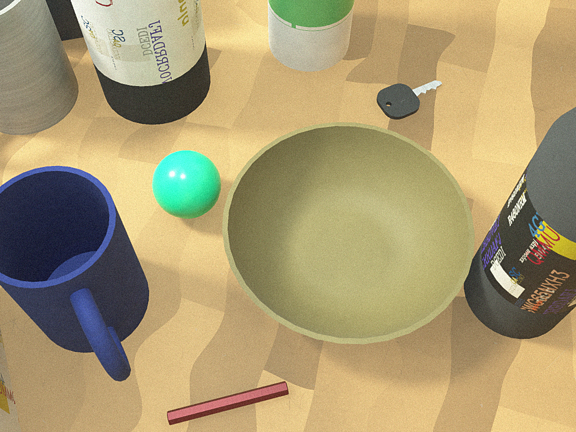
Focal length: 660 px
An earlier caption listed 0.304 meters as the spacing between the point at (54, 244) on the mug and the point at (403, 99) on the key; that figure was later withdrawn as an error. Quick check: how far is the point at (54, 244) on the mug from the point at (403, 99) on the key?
About 0.251 meters.
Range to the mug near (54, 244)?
About 0.377 meters.
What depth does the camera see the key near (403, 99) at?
About 0.463 meters.
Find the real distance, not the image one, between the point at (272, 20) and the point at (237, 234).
About 0.167 meters.
